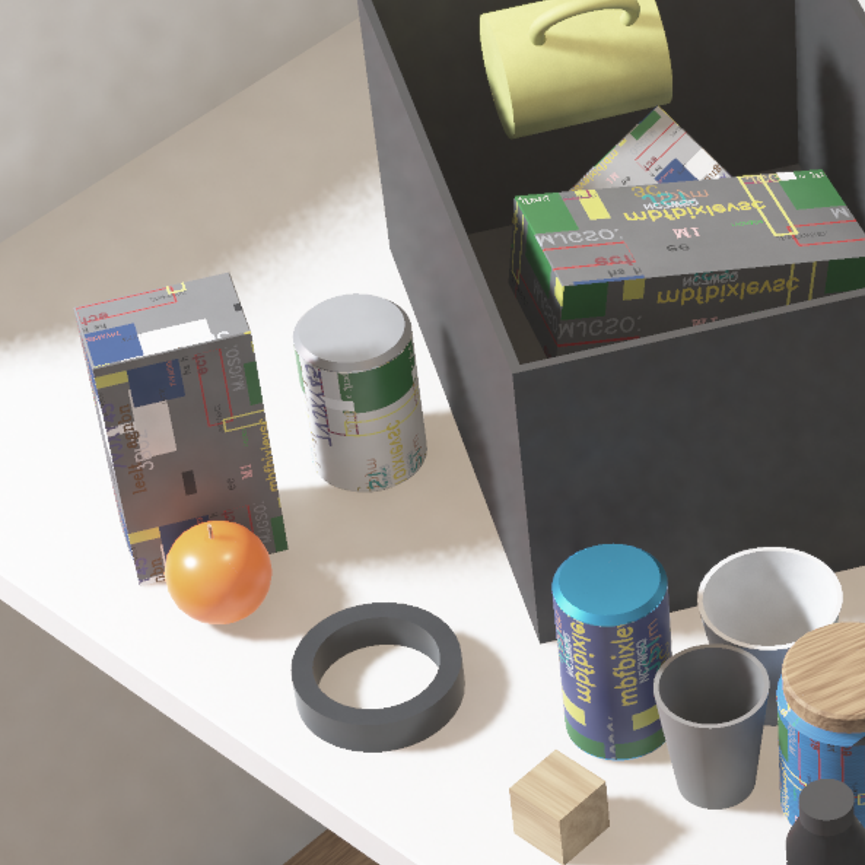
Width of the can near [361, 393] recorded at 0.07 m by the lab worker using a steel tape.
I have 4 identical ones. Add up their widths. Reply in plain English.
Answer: Going by the figure you gave, it's 0.28 m.
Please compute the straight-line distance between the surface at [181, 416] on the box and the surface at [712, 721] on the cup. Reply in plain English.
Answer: 0.36 m
